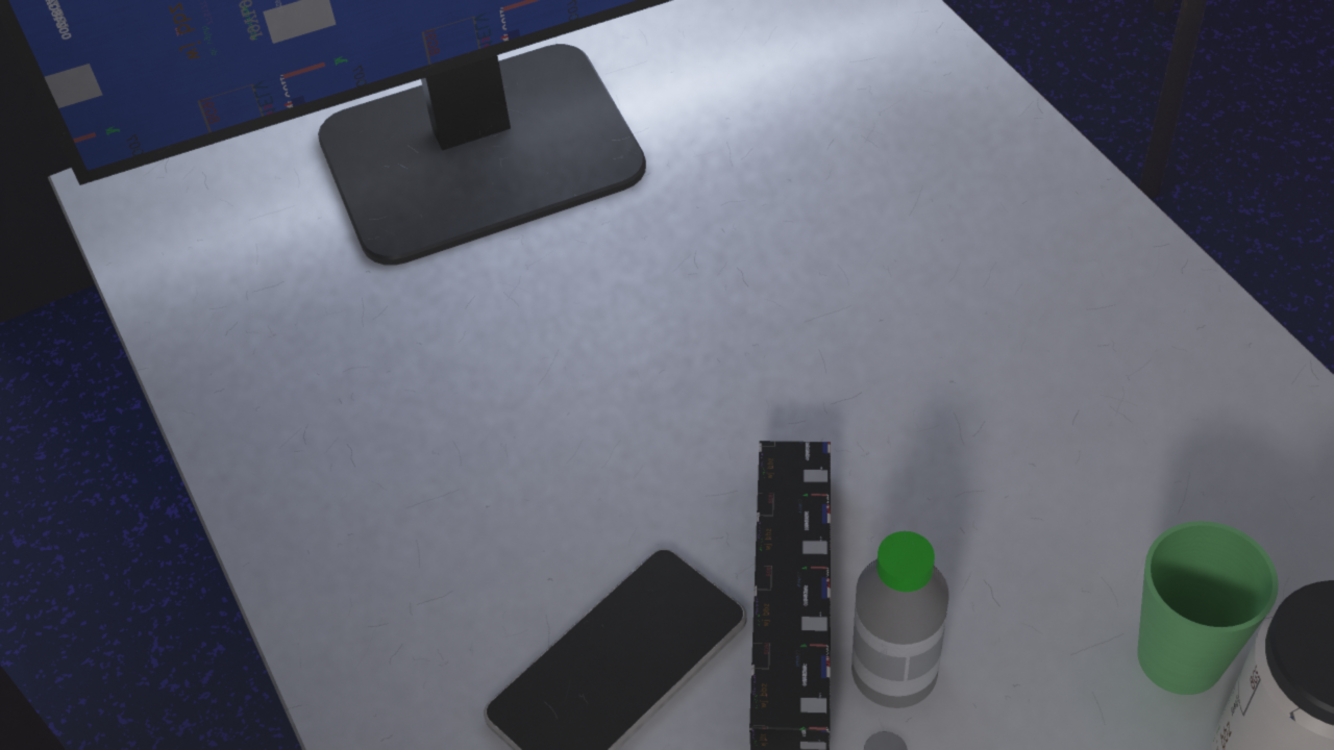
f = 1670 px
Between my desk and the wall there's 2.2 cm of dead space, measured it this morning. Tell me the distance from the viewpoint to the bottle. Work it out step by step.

True size ~ 4.9 cm
Endpoints: (854, 615), (945, 623)
Size in pixels = sqrt((945 - 854)**2 + (623 - 615)**2) = 91 px
Distance from the camera = focal length * true size / size in pixels = 1670 * 4.9 / 91 = 89.9 cm
